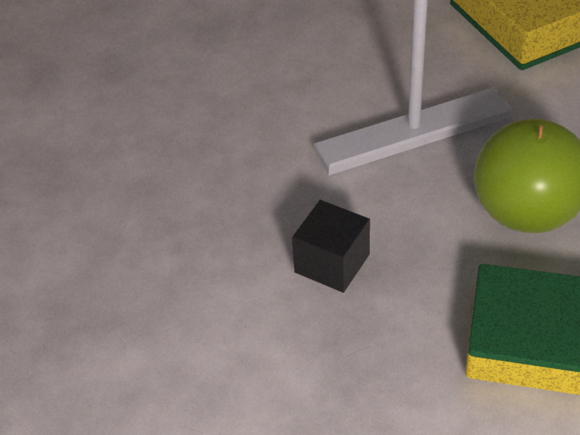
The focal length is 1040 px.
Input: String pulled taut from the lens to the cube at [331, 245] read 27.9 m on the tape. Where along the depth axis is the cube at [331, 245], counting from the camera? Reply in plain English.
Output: It looks closer to 27.9 inches, so I'd double-check that 27.9 m.
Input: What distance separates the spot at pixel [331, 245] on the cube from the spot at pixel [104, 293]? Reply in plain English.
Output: Just about 6.6 inches.
